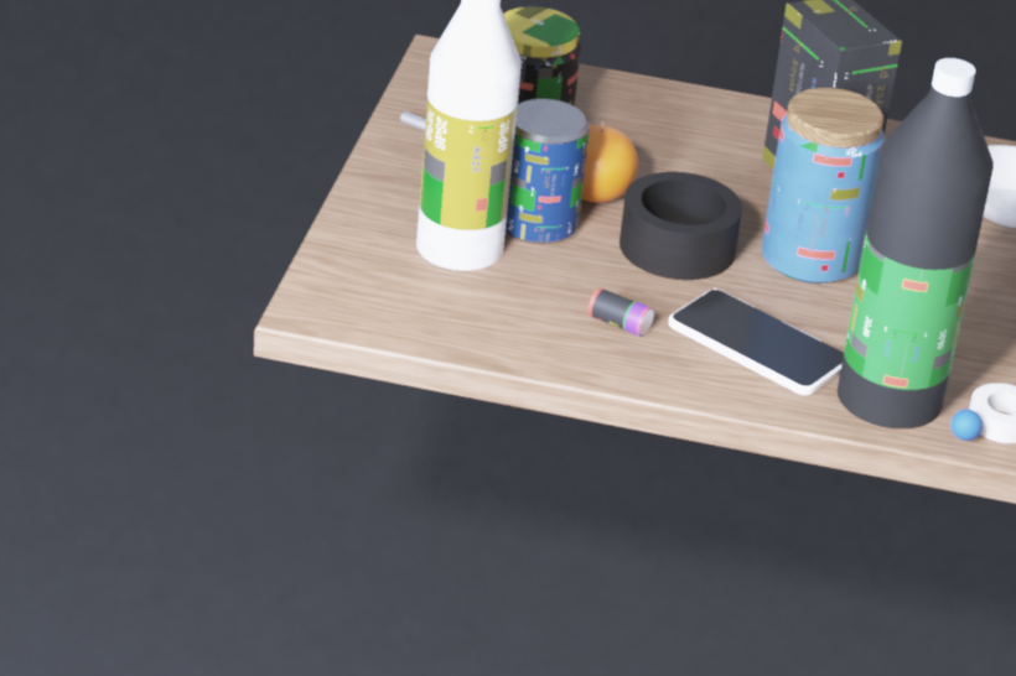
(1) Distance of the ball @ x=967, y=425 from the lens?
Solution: Depth: 2.12 metres.
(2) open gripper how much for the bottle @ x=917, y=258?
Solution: 0.09 metres
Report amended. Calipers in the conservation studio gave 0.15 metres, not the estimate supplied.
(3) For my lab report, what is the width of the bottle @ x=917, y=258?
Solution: According to the information above, 0.15 metres.
